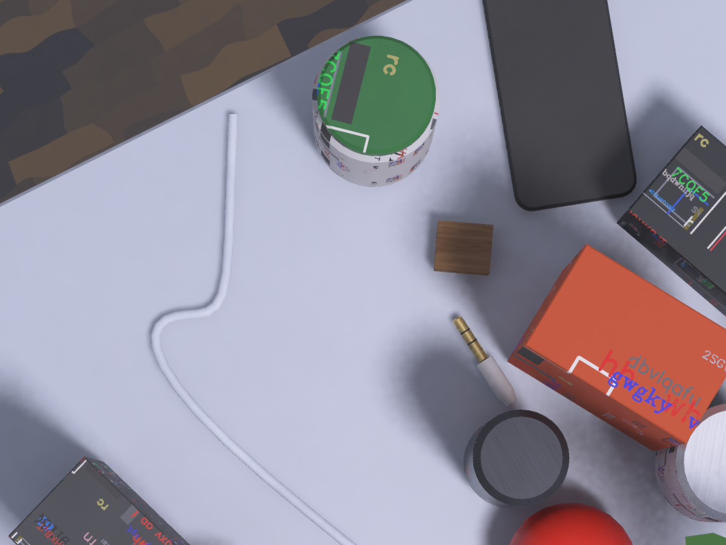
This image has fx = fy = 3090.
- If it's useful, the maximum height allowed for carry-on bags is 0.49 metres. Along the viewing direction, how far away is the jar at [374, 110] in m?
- ~1.69 metres
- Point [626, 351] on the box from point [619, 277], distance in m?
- ~0.04 metres
